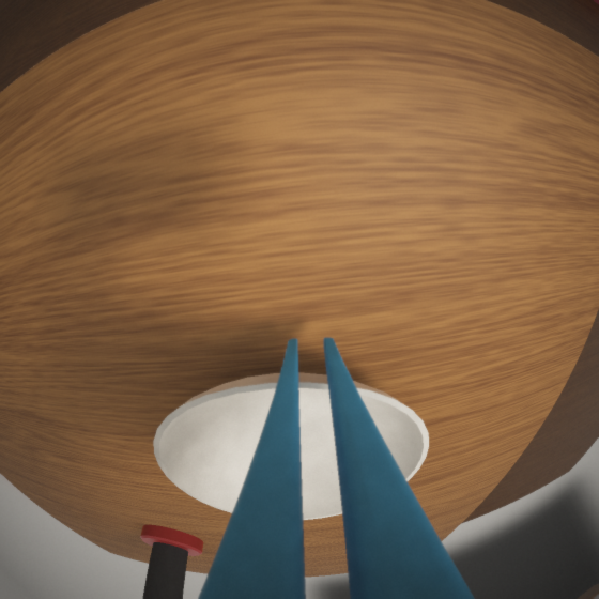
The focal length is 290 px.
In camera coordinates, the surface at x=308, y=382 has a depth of 3.8 inches.
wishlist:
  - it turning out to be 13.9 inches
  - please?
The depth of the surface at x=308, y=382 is 3.8 inches.
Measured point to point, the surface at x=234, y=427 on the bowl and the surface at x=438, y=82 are 7.6 inches apart.
